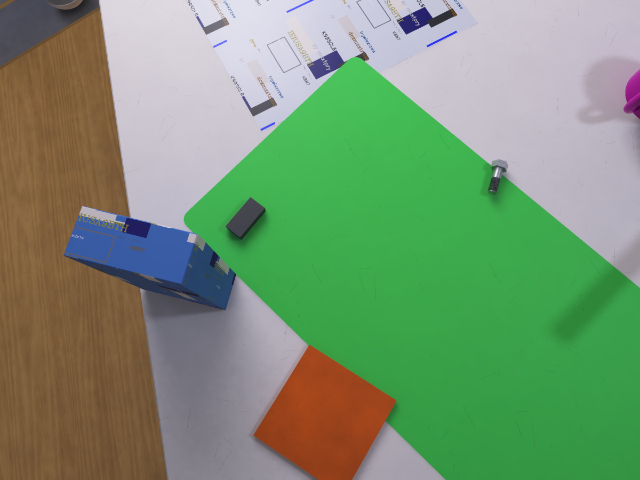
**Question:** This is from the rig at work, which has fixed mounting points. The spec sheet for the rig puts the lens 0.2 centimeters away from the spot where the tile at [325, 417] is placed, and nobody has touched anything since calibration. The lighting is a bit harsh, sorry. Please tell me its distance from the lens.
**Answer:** About 49.6 centimeters, going by the photo. Is 0.2 centimeters a typo?

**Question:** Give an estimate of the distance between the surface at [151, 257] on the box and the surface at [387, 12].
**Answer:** About 43.6 centimeters apart.

